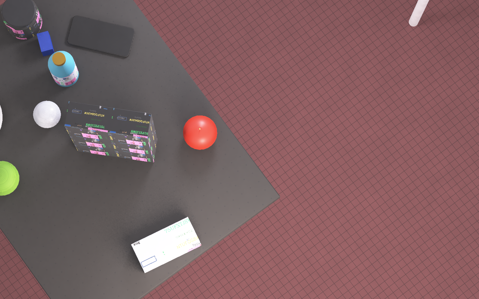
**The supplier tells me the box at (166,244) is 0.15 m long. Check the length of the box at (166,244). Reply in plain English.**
The span of the box at (166,244) along its longest direction is 0.15 m.

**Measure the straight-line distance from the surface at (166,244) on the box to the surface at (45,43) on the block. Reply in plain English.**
From the surface at (166,244) on the box to the surface at (45,43) on the block it is 0.58 m.

